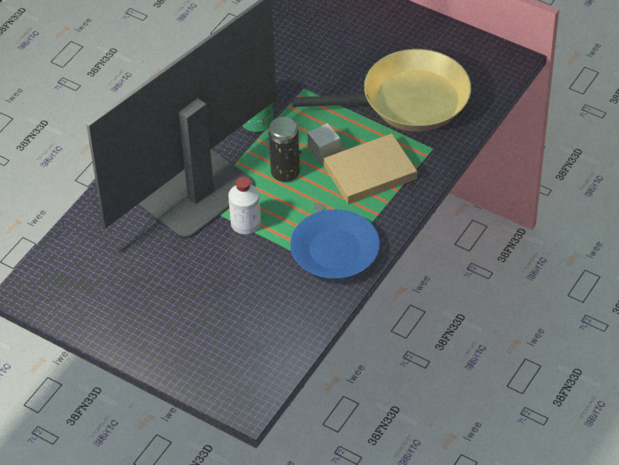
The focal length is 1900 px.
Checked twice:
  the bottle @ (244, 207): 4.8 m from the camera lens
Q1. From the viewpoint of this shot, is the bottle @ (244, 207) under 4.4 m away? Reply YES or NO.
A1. NO.

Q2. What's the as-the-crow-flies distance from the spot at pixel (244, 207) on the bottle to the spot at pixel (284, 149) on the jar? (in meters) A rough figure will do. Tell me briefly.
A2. Straight line: 0.2 m.

